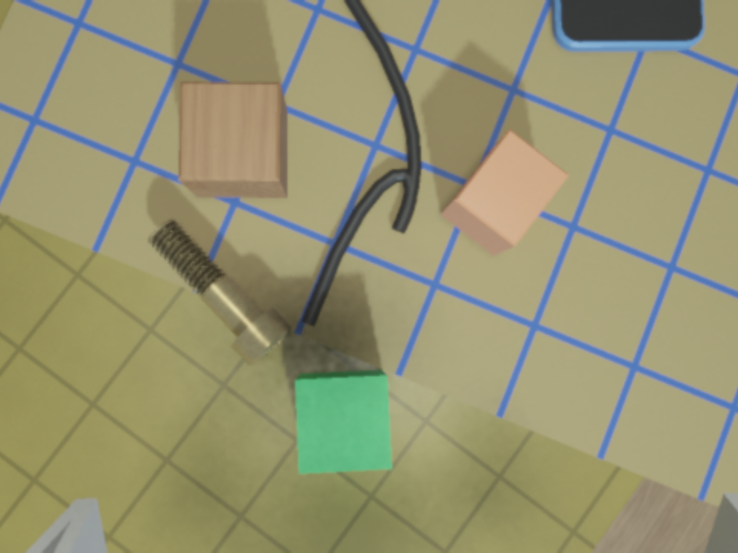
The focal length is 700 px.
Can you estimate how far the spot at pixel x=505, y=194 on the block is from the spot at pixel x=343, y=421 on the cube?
approximately 113 millimetres

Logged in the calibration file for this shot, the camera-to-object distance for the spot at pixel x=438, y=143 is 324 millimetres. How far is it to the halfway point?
162 millimetres

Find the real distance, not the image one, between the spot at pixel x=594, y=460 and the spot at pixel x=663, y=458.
approximately 31 millimetres

